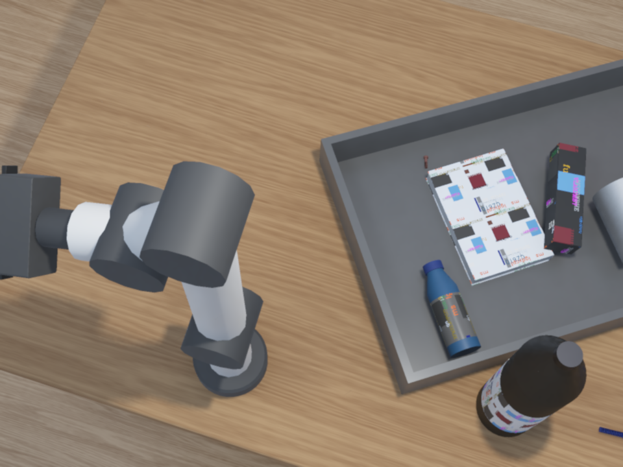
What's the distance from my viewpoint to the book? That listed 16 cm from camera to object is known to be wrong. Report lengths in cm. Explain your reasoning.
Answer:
True span ≈ 13.6 cm
Opposite edges: (449, 232), (527, 199)
Span in the image = sqrt((527 - 449)^2 + (232 - 199)^2) = 85 px
Focal length ≈ 870 px
Depth = focal length * true span / span in the image = 870 * 13.6 / 85 = 139.2 cm
